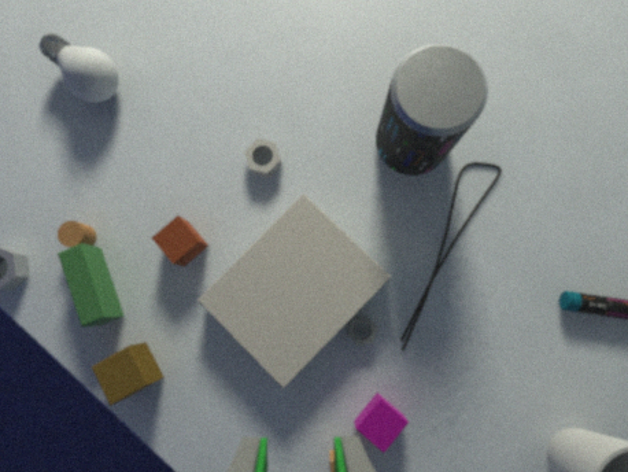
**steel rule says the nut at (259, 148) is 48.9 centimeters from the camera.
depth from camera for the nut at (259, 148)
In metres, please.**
0.489 m

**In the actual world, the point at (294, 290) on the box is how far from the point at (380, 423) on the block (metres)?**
0.158 m

